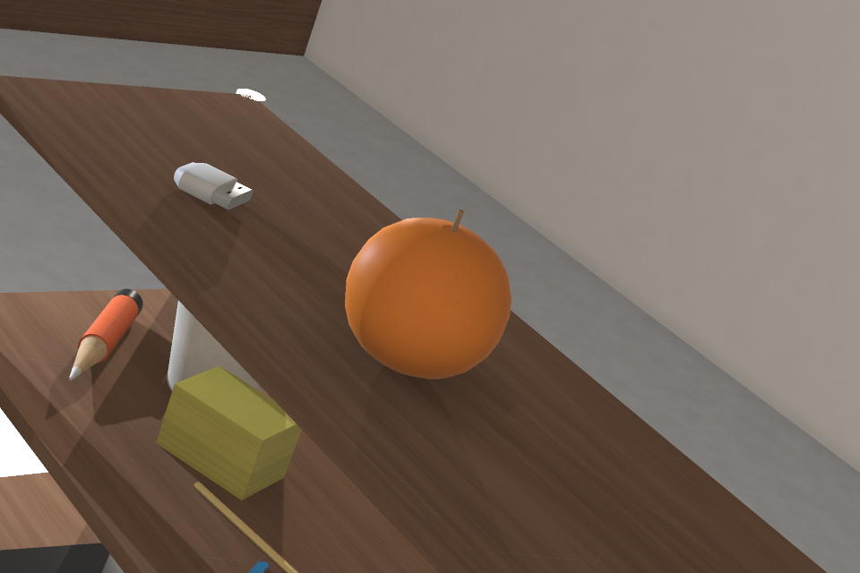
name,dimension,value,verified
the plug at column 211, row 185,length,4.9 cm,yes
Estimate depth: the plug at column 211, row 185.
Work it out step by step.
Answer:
Real size ≈ 4.9 cm (as stated)
Edges: (177, 168), (244, 202)
Size in the image = sqrt((244 - 177)^2 + (202 - 168)^2) = 75 px
Focal length ≈ 1580 px
Depth = focal length * real size / size in the image = 1580 * 4.9 / 75 = 103.2 cm
